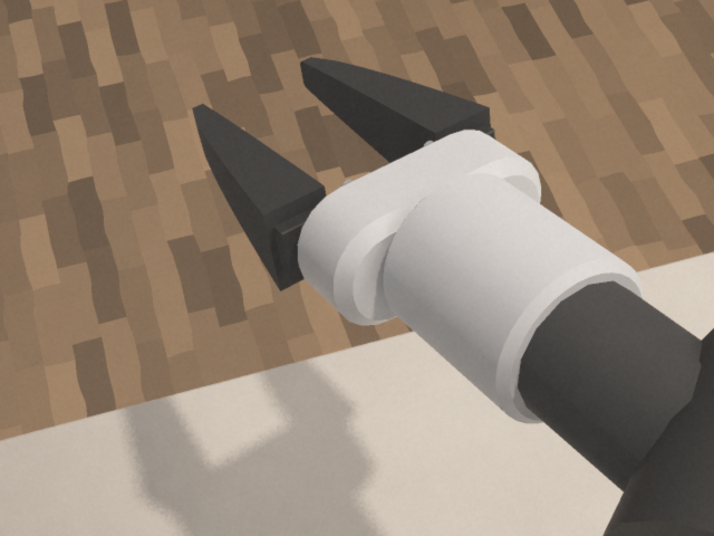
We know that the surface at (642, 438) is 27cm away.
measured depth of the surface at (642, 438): 27cm
